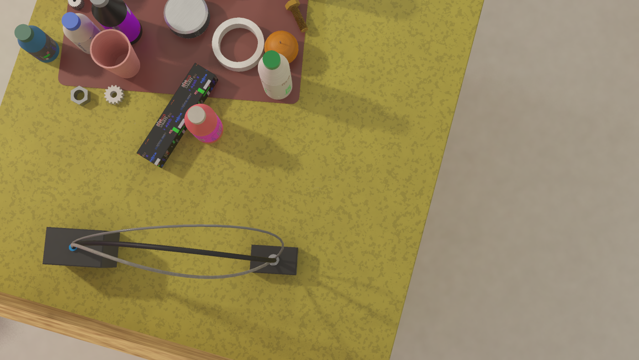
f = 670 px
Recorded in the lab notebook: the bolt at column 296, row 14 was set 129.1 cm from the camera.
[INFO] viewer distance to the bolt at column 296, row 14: 129.1 cm
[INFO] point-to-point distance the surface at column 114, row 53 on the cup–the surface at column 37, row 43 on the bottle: 13.6 cm
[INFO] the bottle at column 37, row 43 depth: 122.3 cm
